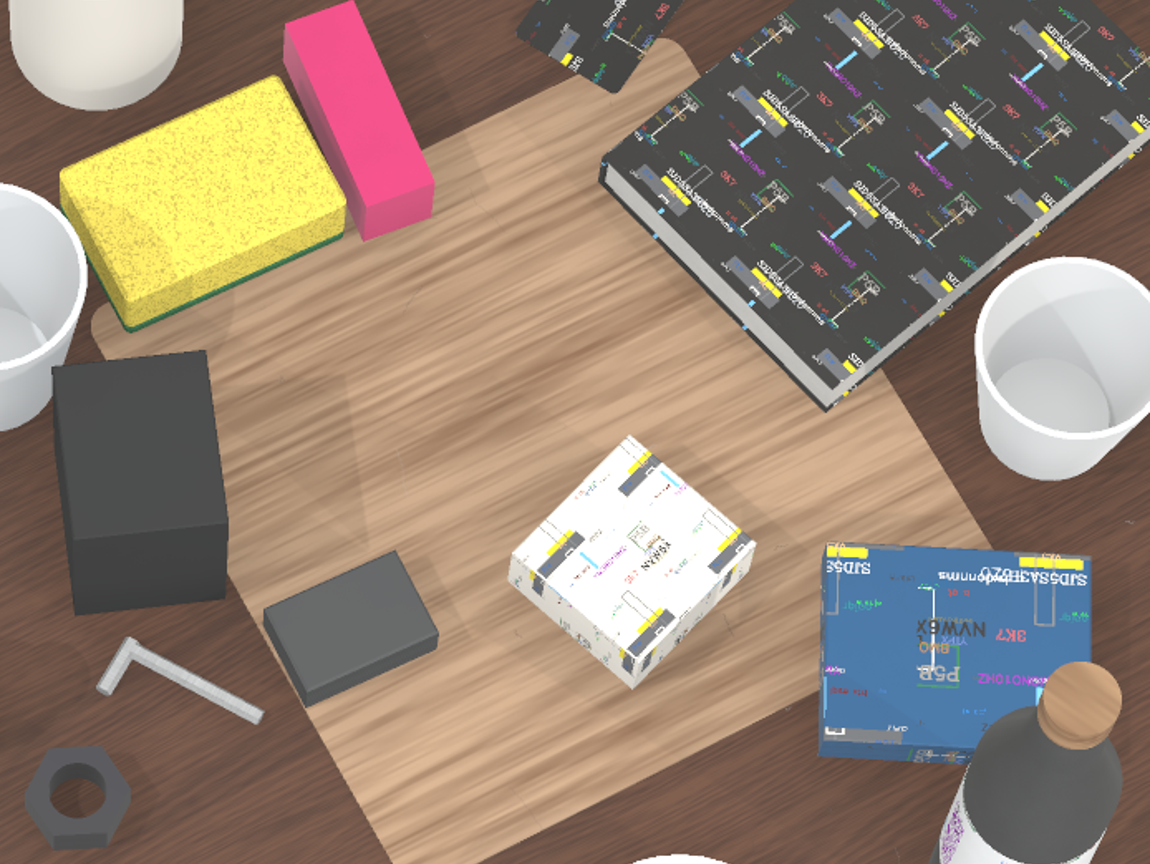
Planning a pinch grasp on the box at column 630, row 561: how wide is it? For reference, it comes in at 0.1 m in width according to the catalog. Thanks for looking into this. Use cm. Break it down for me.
True span = 10.0 cm (your figure)
So the width is 10.0 cm.
